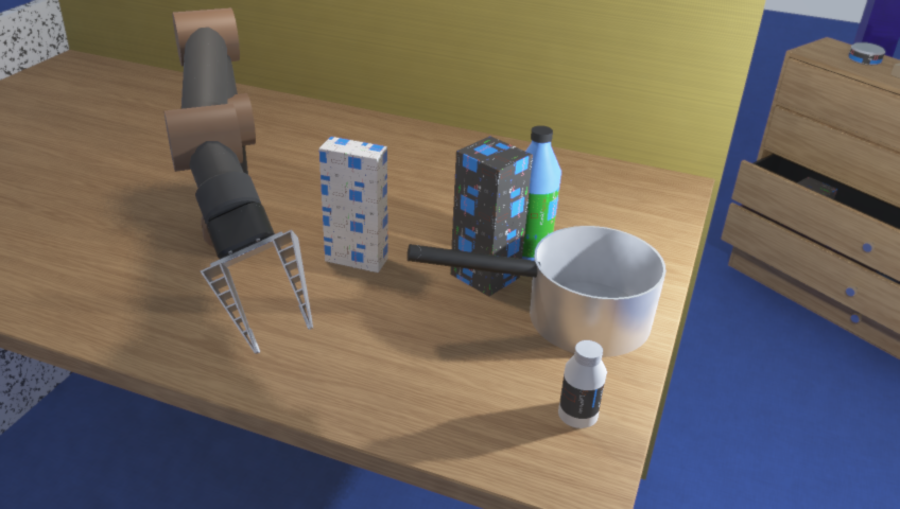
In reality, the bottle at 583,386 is 46 mm wide.
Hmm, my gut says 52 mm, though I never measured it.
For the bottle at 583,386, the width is 46 mm.
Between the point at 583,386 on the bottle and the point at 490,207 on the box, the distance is 283 mm.
